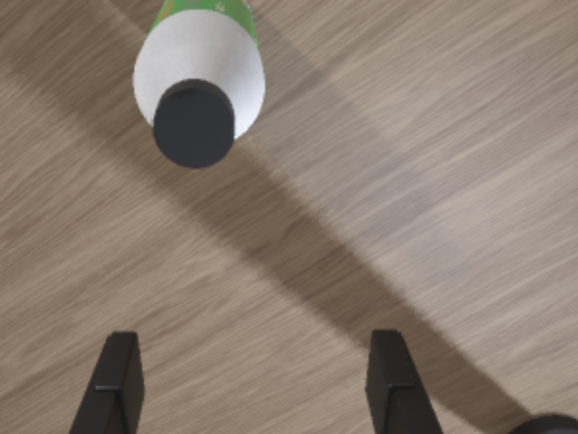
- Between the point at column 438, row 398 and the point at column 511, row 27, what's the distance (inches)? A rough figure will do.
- 13 inches
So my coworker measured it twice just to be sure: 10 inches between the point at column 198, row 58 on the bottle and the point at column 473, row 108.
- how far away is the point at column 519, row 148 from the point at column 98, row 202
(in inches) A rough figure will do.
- 12 inches
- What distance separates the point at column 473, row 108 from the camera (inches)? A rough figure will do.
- 17 inches
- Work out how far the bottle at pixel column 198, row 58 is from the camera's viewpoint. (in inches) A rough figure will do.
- 10 inches
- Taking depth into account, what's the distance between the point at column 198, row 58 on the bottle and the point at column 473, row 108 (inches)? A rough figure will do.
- 10 inches
